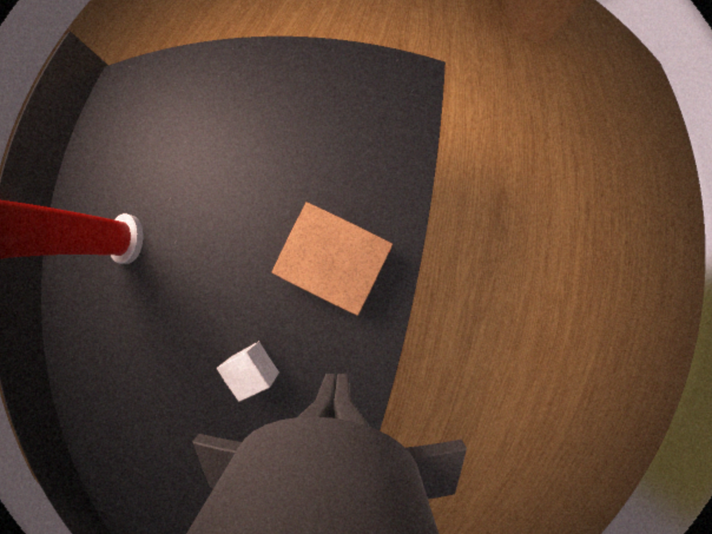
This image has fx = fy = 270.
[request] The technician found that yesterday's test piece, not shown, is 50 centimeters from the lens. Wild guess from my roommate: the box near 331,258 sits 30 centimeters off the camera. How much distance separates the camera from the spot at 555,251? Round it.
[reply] 103 centimeters
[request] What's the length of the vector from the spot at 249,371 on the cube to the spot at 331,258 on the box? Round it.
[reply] 19 centimeters
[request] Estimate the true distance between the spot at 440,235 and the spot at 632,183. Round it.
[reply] 167 centimeters
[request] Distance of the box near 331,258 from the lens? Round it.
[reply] 33 centimeters
